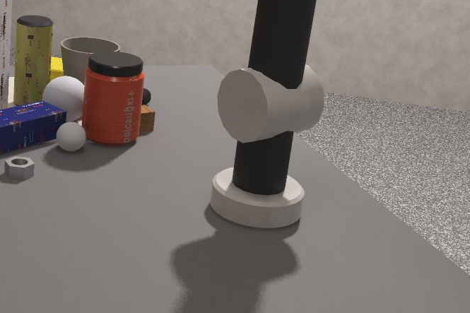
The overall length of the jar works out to 132 millimetres.
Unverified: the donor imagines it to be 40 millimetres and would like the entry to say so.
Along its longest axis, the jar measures 132 millimetres.
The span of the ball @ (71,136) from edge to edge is 38 millimetres.
